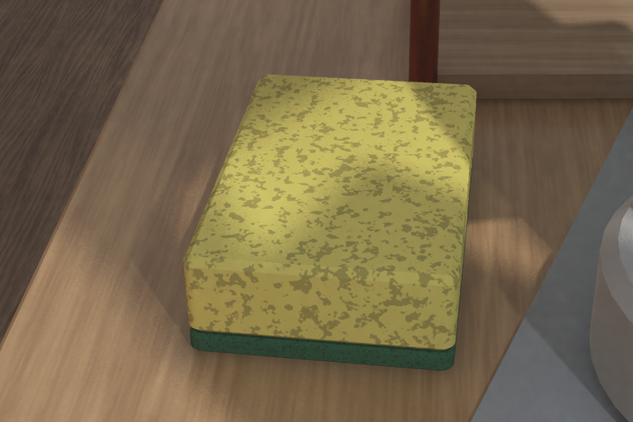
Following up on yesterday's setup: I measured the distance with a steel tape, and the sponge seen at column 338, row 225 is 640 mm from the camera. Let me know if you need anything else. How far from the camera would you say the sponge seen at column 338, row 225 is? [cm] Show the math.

Distance = 64.0 cm (given)
So the depth is 64.0 cm.
